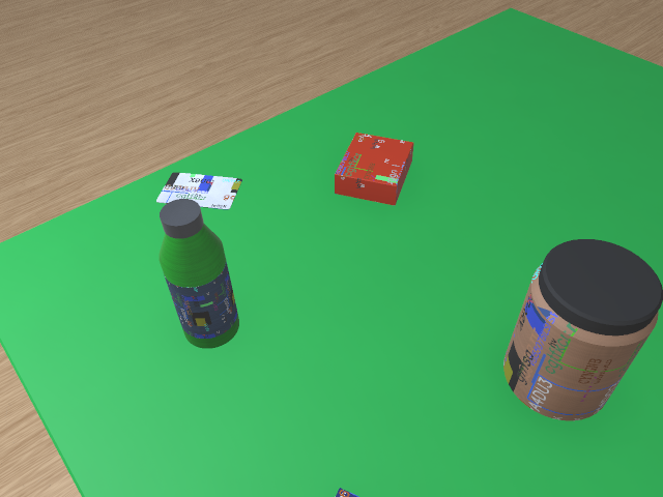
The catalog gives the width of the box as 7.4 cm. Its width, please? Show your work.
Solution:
Actual size = 7.4 cm (given)
So the width is 7.4 cm.
